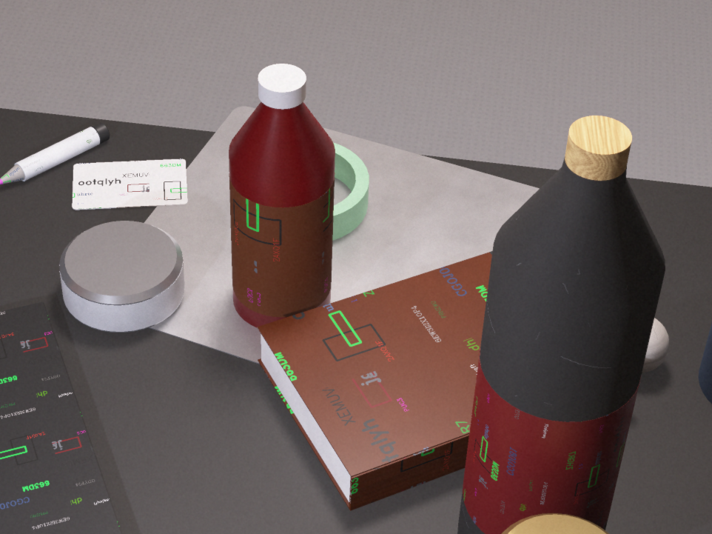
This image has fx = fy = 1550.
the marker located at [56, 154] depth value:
1188 mm
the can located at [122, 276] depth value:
1057 mm
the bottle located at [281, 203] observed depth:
992 mm
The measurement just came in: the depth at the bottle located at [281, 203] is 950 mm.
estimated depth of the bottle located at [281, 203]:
950 mm
